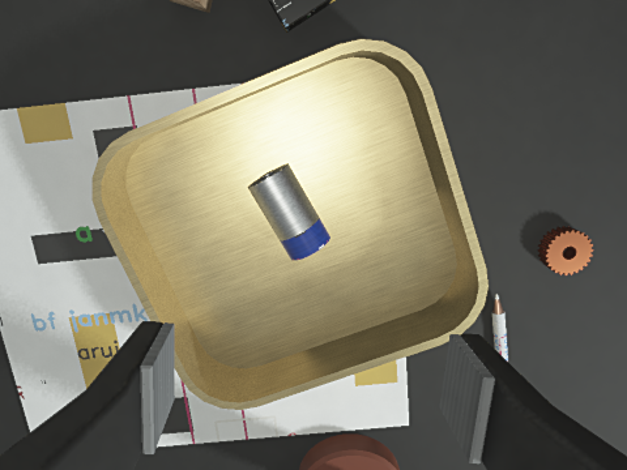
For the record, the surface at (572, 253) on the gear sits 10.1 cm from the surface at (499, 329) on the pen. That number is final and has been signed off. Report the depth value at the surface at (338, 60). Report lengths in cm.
42.7
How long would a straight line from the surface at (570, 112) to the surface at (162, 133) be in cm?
37.3
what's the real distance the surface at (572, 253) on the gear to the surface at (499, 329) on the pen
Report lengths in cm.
10.1
